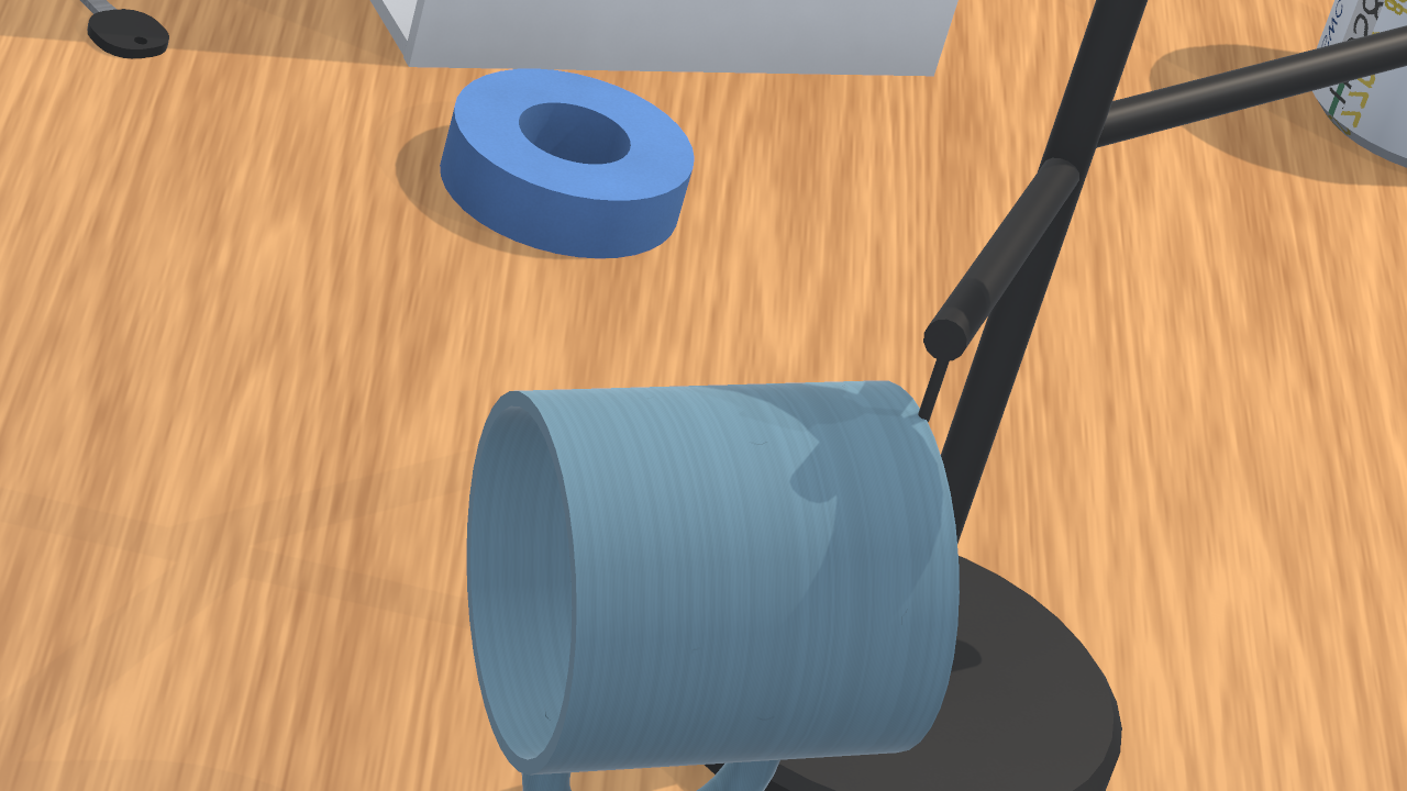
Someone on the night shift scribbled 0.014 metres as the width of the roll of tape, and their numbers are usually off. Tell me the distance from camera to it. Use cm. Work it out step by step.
True span ≈ 6.7 cm
Edges: (447, 134), (685, 193)
Apparent span = √((685 - 447)² + (193 - 134)²) = 245 px
Focal length ≈ 4070 px
Distance from the camera = focal length × true span / apparent span = 4070 × 6.7 / 245 = 111.3 cm
